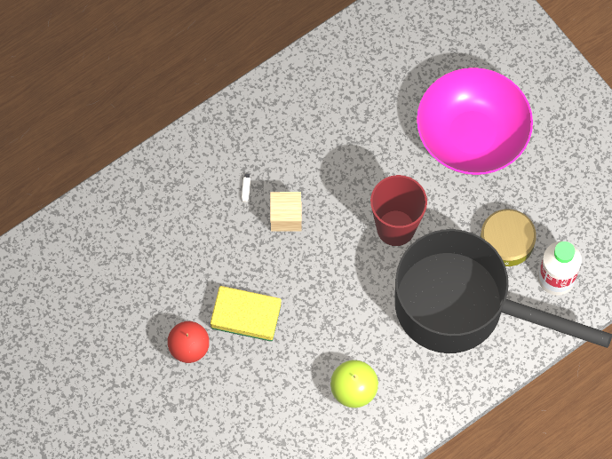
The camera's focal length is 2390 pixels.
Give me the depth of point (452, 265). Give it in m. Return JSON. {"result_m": 3.69}
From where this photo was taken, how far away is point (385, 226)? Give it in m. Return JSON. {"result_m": 3.61}
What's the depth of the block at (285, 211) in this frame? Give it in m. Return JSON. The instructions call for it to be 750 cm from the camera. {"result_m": 3.68}
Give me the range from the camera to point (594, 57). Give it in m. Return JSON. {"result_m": 4.7}
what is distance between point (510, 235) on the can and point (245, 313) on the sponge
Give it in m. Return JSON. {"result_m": 0.43}
